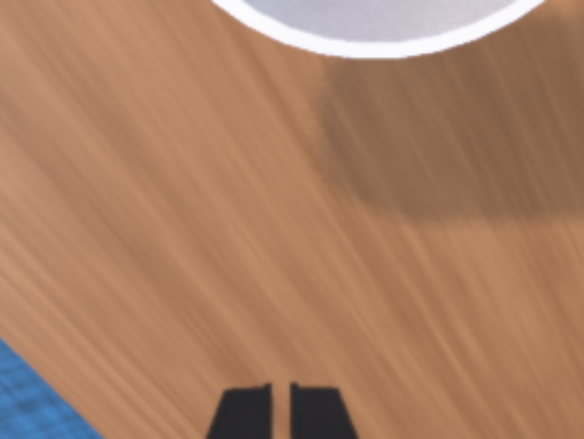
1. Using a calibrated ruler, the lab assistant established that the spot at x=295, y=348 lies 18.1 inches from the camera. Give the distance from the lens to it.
18.1 inches.
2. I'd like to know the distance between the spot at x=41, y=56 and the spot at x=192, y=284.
Approx. 5 inches.
